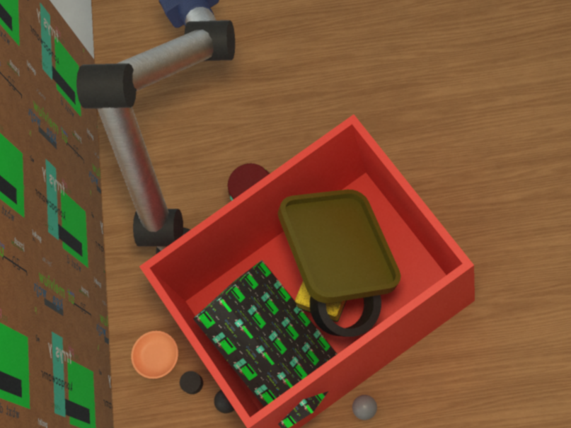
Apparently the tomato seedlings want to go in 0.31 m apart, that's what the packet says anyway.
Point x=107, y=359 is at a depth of 2.58 m.
